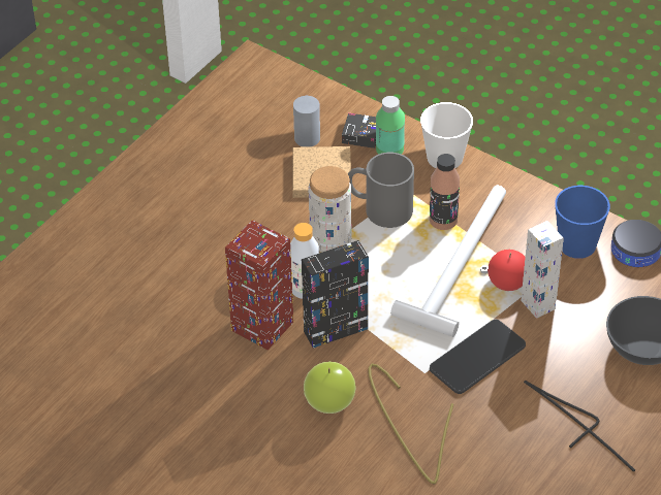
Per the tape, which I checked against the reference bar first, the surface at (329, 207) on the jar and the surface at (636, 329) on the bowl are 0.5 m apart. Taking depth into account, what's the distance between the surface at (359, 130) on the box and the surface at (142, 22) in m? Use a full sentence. Between the surface at (359, 130) on the box and the surface at (142, 22), the distance is 1.6 m.
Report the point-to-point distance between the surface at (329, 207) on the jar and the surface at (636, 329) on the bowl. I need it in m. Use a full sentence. From the surface at (329, 207) on the jar to the surface at (636, 329) on the bowl it is 0.5 m.
